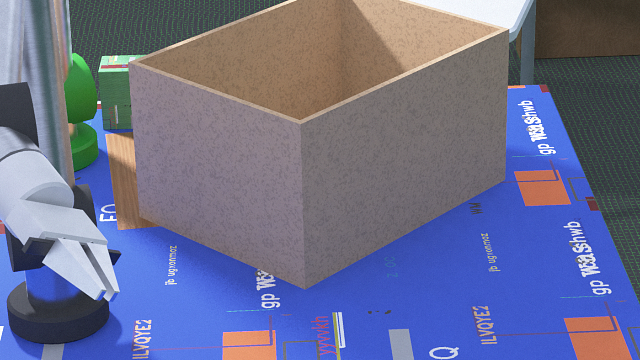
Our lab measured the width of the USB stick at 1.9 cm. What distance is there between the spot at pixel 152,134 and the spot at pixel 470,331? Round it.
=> approx 50 cm
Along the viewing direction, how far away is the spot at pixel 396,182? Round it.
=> It's about 216 cm away.
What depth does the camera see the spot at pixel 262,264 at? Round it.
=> Roughly 213 cm.
